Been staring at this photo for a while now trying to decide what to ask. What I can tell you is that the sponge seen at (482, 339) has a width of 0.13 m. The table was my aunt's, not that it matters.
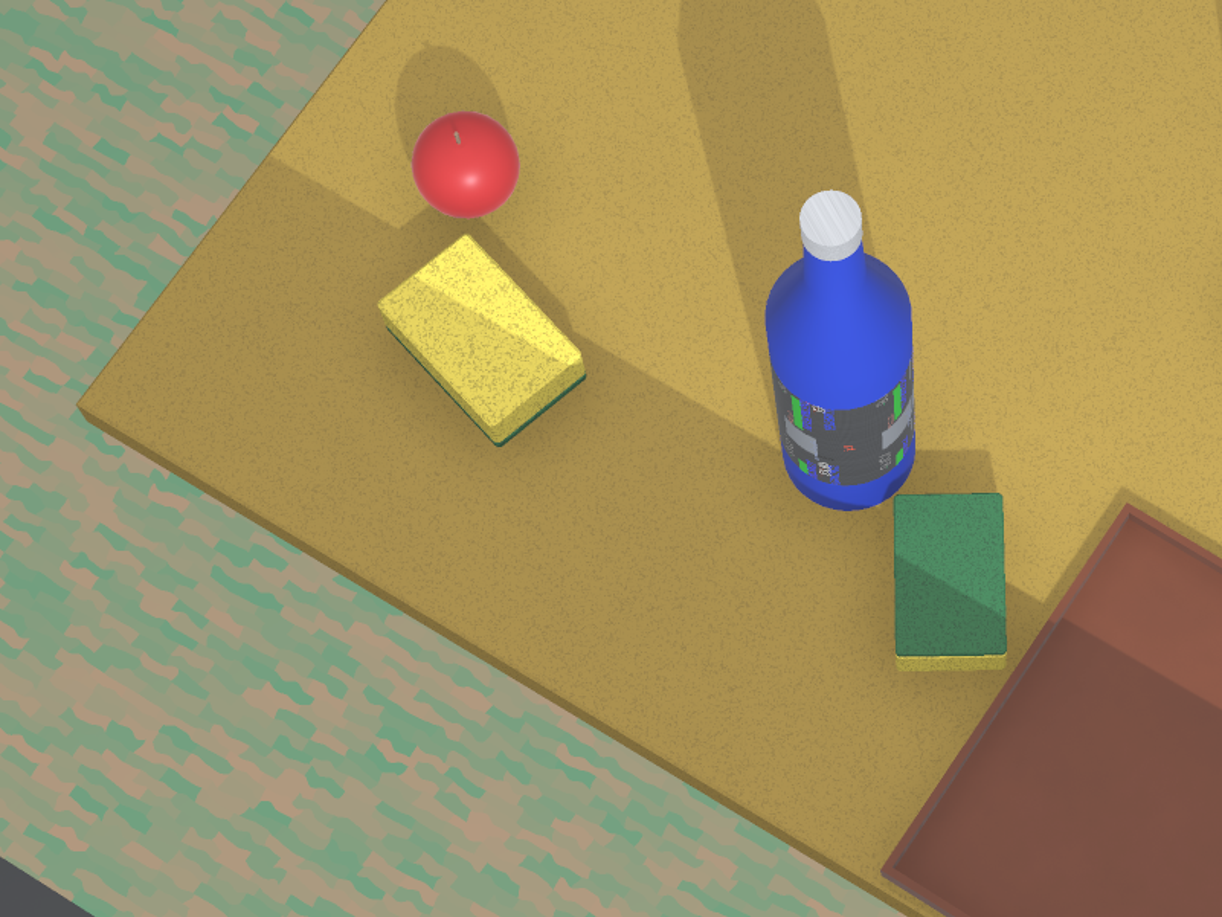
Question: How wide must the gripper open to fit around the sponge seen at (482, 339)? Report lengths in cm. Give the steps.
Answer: True size = 13.0 cm (your figure)
There's nothing to calculate: the width is 13.0 cm.
